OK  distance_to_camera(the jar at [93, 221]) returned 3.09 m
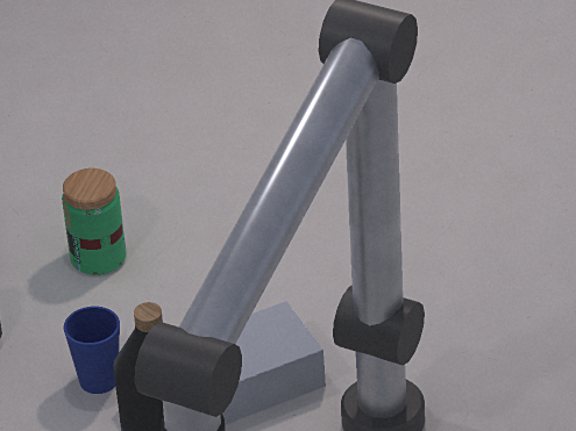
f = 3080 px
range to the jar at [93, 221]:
3.09 m
